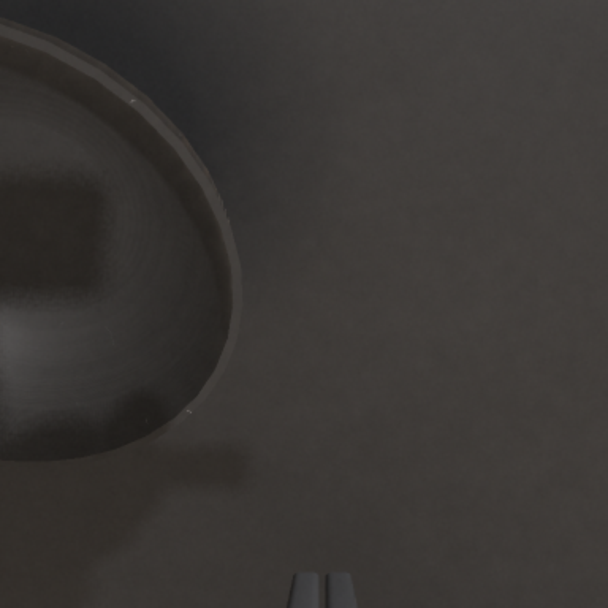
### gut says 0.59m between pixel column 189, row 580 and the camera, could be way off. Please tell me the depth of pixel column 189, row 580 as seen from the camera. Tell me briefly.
Maybe 0.422m.

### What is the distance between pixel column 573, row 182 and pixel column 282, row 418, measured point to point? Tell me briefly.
About 0.153m apart.

